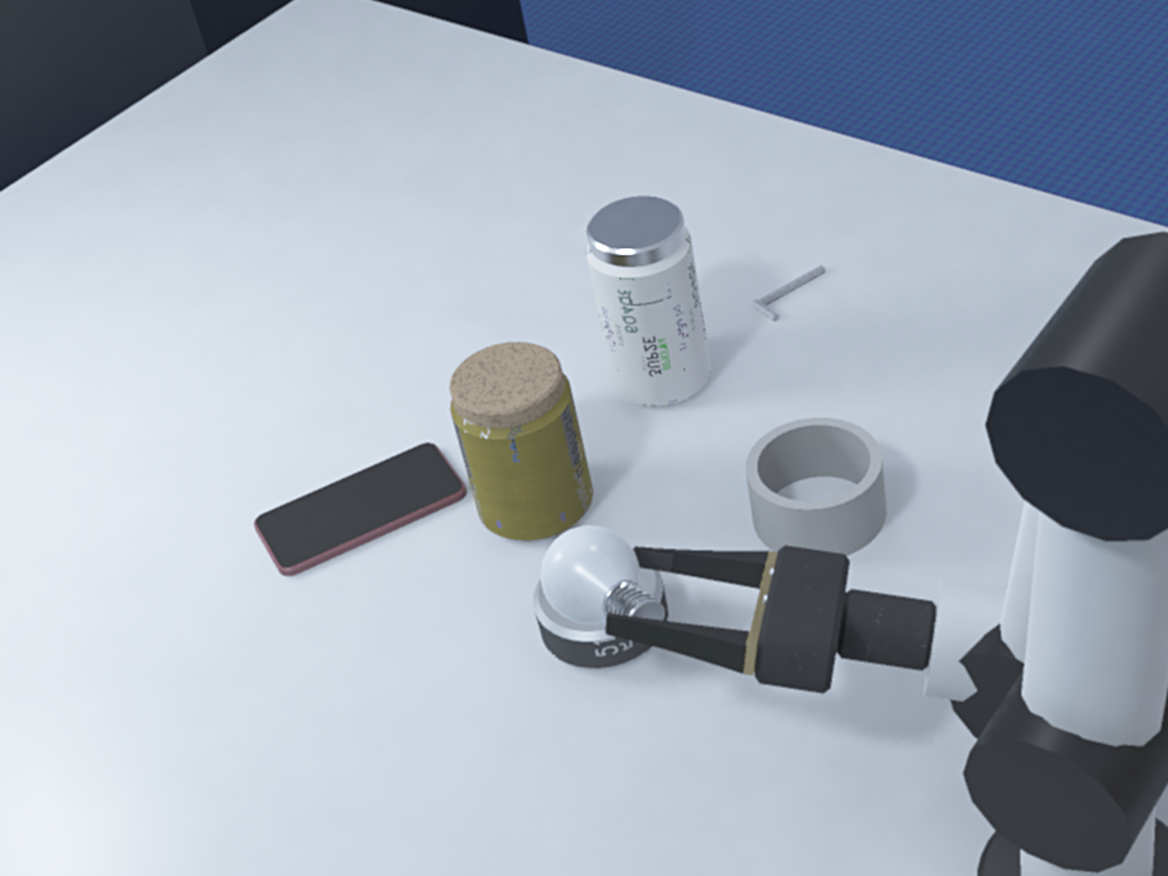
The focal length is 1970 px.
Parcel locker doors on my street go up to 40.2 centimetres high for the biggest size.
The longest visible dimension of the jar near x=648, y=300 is 15.4 centimetres.
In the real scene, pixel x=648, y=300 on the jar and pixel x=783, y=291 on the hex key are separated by 18.2 centimetres, point to point.
